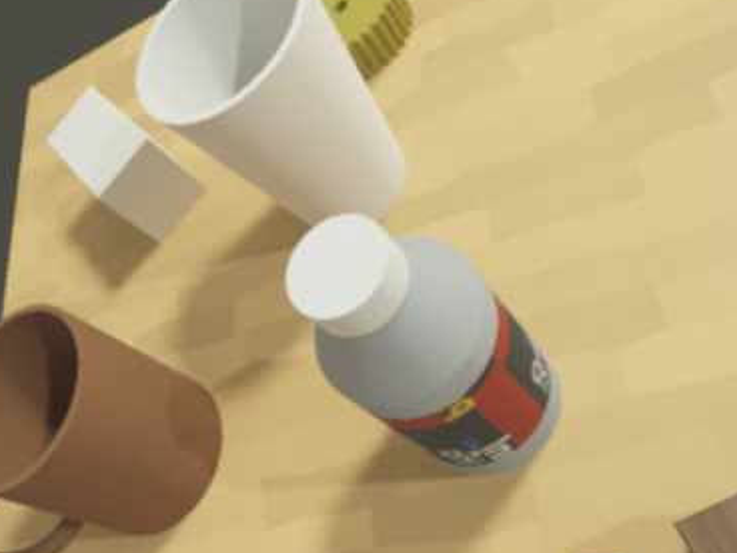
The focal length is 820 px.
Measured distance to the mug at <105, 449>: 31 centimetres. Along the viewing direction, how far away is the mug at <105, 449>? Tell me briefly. Based on your figure, 31 centimetres.
